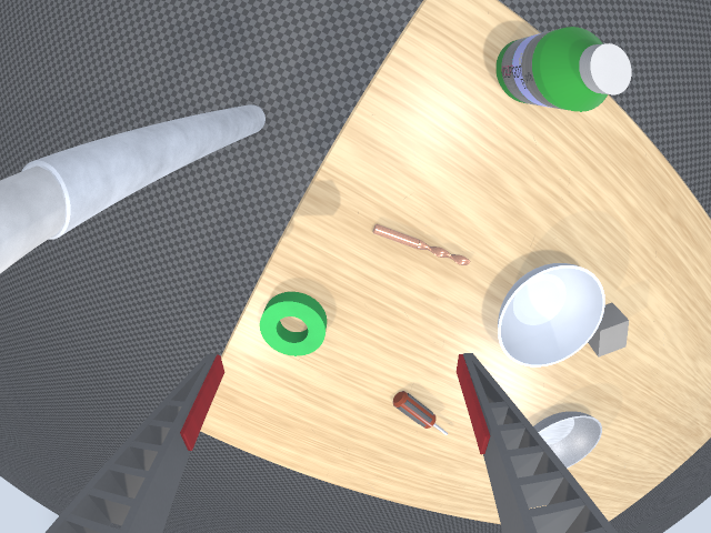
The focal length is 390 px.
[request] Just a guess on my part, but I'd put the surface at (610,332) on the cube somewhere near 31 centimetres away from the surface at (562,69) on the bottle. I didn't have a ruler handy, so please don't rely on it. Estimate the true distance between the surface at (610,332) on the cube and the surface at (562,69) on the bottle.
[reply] The 3D distance between the surface at (610,332) on the cube and the surface at (562,69) on the bottle comes to 28.9 centimetres.
